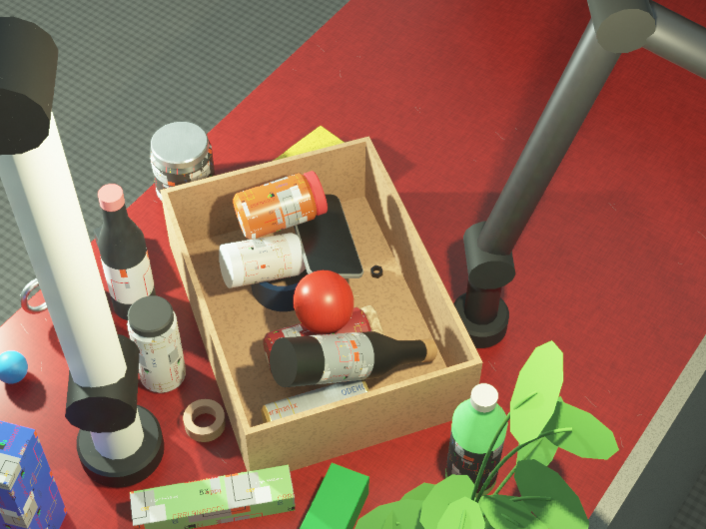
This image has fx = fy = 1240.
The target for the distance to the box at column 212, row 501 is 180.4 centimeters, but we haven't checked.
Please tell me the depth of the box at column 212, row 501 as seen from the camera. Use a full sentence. Along the camera's viewing axis, the box at column 212, row 501 is 148.6 centimeters out.
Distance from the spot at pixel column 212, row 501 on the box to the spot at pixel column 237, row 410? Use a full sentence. The segment joining the spot at pixel column 212, row 501 on the box and the spot at pixel column 237, row 410 has a length of 11.7 centimeters.
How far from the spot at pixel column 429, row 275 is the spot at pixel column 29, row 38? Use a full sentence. From the spot at pixel column 29, row 38 to the spot at pixel column 429, row 275 it is 69.7 centimeters.
